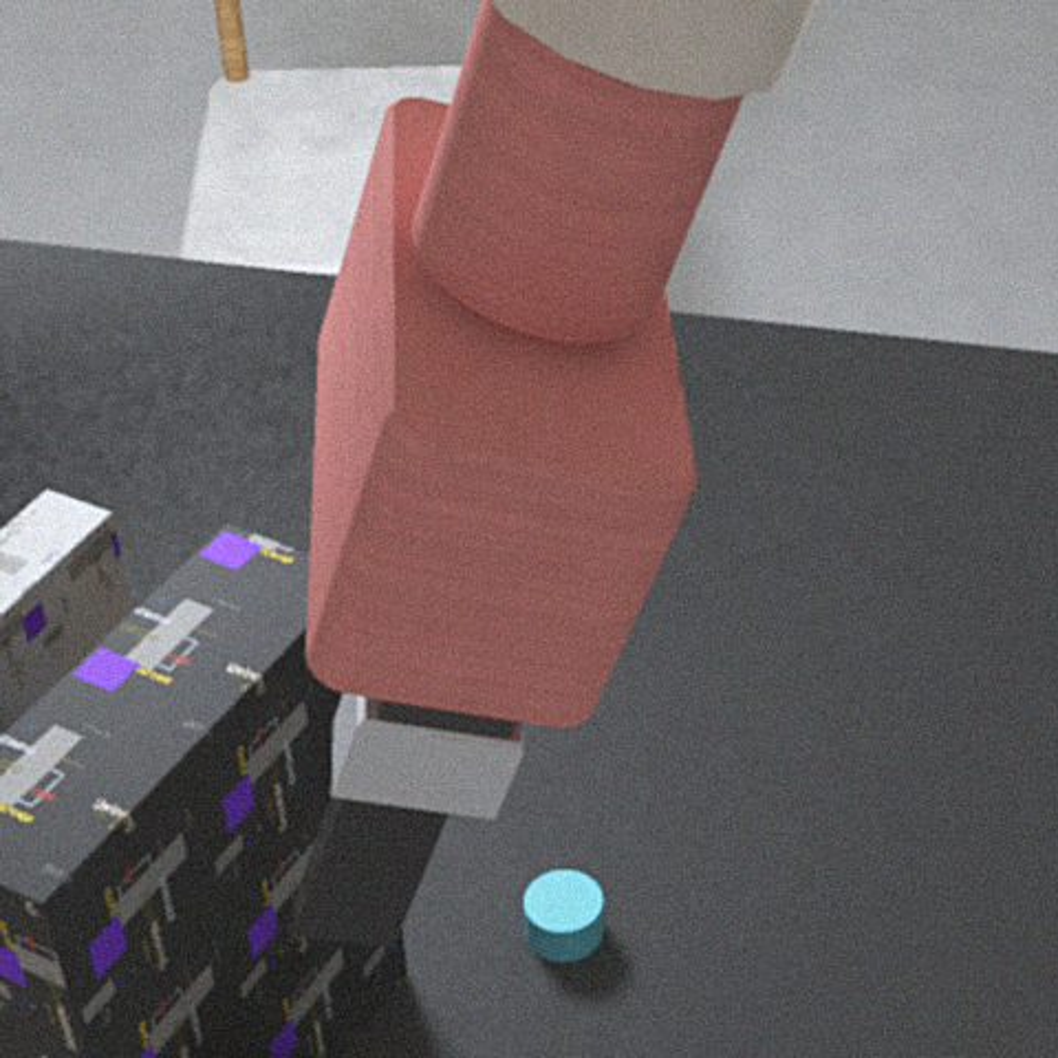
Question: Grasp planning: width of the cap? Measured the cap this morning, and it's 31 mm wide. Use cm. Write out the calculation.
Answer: Physical size = 3.1 cm (from the question)
So the width is 3.1 cm.
